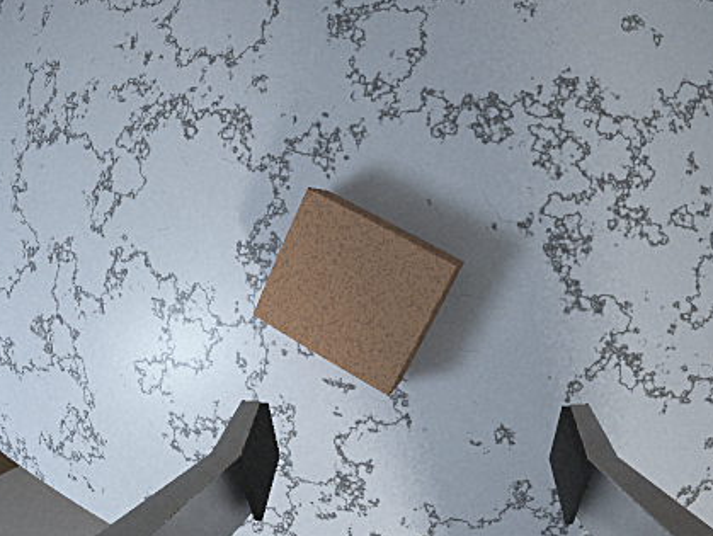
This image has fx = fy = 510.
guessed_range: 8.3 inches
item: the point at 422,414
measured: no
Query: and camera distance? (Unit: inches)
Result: 11.5 inches
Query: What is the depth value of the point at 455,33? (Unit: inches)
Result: 10.6 inches
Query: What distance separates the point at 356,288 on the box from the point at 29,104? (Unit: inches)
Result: 14.3 inches
